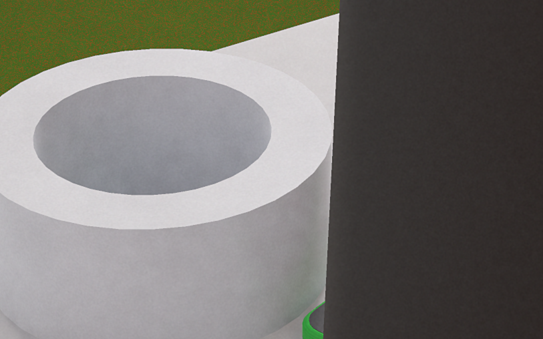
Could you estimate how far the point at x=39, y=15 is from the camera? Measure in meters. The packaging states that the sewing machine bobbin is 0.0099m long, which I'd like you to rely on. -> 2.75
